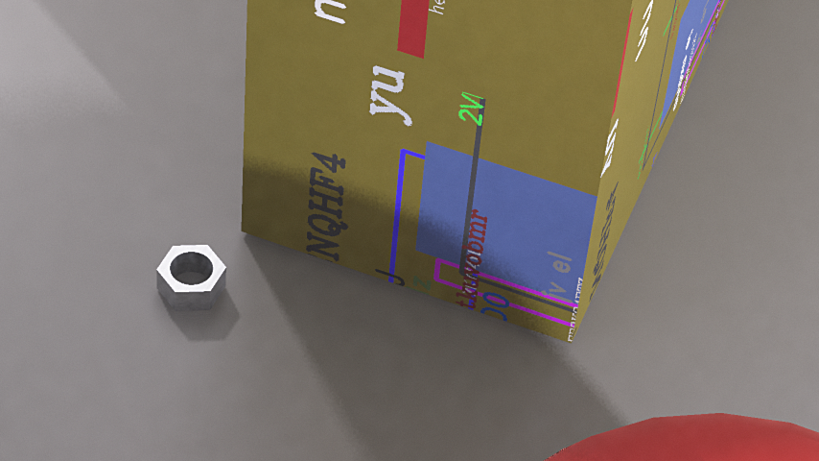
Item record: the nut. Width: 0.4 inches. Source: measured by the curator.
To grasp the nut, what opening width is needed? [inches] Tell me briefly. 0.4 inches wide.
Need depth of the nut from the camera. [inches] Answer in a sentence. The camera is 16.6 inches from the nut.
